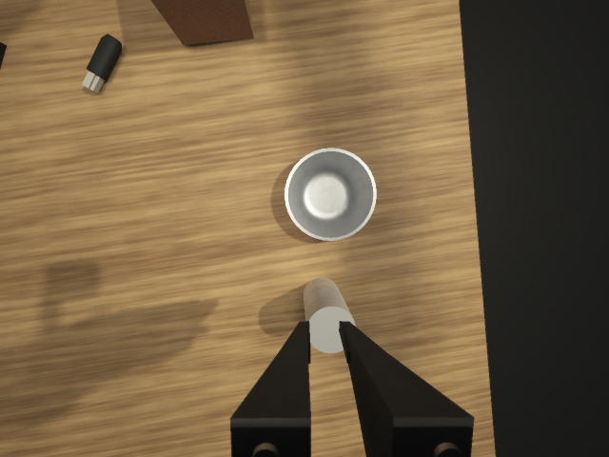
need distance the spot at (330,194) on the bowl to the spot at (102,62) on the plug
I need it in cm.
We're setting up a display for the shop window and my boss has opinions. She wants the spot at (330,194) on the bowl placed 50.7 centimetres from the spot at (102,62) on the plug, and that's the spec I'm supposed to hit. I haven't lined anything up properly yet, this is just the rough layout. 25.1
